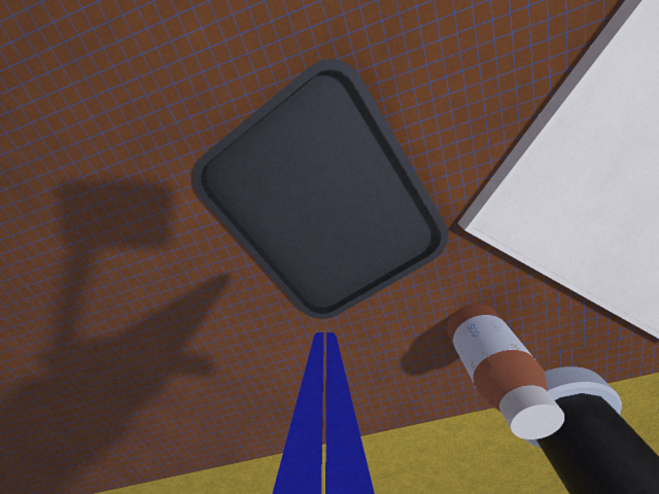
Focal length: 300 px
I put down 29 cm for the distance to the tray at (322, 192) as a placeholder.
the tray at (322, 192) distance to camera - 20.8 cm
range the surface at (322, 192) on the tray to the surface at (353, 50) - 8.6 cm
